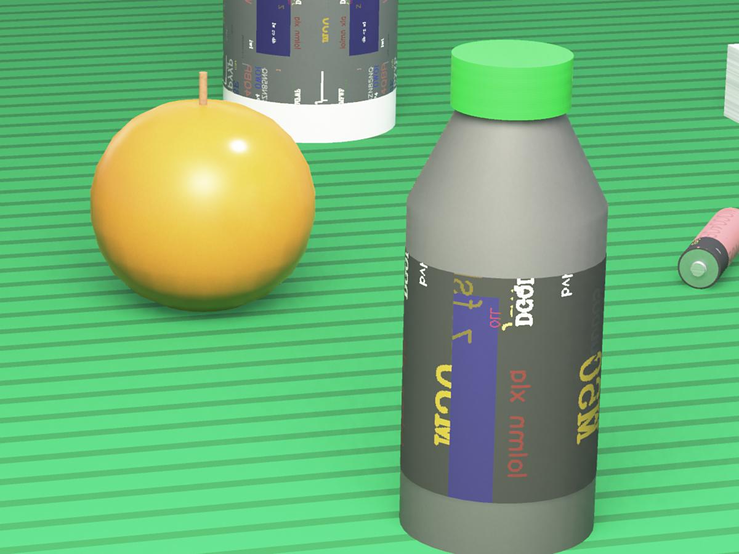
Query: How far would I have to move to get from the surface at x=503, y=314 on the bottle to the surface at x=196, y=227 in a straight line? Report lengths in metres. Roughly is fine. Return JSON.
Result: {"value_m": 0.19}
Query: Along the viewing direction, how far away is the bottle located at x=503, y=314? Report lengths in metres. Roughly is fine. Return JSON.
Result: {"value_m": 0.71}
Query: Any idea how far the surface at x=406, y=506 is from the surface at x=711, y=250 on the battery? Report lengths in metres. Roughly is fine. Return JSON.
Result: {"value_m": 0.23}
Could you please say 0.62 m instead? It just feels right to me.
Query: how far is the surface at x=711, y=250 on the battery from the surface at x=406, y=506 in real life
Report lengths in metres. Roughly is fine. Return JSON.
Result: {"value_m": 0.23}
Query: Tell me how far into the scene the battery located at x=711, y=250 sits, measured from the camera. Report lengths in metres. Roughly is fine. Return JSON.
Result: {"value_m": 0.94}
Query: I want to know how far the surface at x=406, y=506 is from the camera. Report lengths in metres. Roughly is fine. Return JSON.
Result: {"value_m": 0.74}
